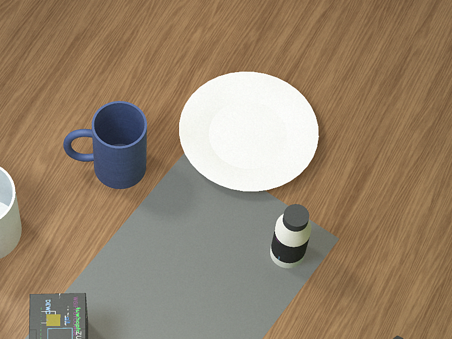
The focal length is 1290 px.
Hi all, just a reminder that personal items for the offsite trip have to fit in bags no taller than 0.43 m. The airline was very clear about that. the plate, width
About 0.18 m.

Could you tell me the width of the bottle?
About 0.04 m.

